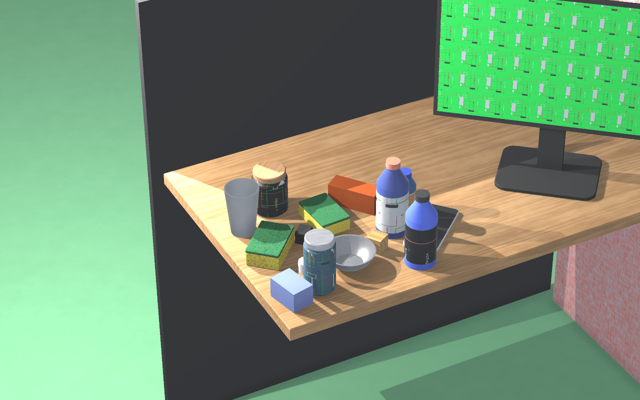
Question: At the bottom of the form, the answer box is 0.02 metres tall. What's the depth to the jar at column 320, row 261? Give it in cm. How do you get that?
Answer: Actual size ≈ 13.6 cm
Endpoints: (319, 228), (319, 295)
Size in pixels = 295 - 228 = 67 px
Focal length ≈ 1730 px
Distance from the camera = focal length * actual size / size in pixels = 1730 * 13.6 / 67 = 351.2 cm
